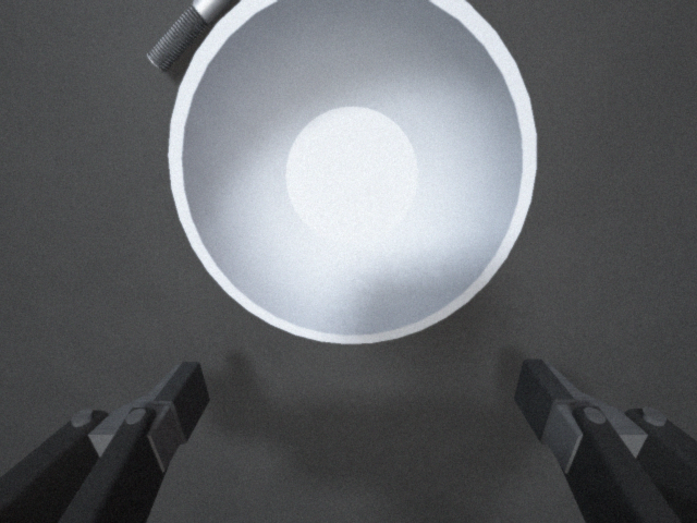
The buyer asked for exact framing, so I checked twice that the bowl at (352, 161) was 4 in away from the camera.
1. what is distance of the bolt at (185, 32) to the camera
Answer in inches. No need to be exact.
3 in
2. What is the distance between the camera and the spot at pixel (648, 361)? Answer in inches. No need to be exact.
5 in
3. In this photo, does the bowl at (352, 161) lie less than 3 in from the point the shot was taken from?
no
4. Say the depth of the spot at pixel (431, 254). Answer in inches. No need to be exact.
4 in
